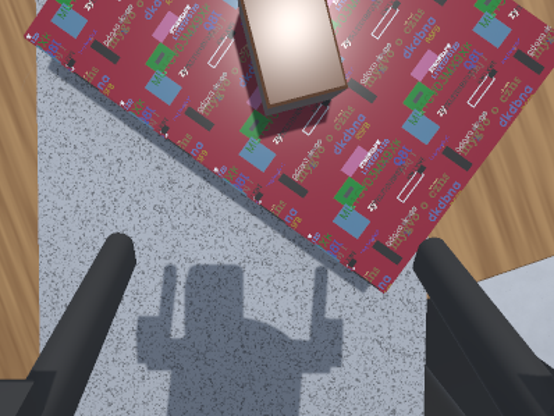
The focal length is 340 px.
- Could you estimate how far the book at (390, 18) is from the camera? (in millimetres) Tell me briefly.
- Somewhere near 169 mm.
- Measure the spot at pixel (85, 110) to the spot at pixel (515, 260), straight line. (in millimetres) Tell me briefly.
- Just about 282 mm.
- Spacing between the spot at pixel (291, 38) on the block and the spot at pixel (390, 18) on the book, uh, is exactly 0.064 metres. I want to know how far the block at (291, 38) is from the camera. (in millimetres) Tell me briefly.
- It's 128 mm away.
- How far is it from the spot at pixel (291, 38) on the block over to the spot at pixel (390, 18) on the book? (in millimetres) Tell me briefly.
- The stated value is 64 mm.
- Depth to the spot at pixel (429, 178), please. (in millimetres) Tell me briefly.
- The depth is 175 mm.
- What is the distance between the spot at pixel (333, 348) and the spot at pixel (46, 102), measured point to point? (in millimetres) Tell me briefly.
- I get 224 mm.
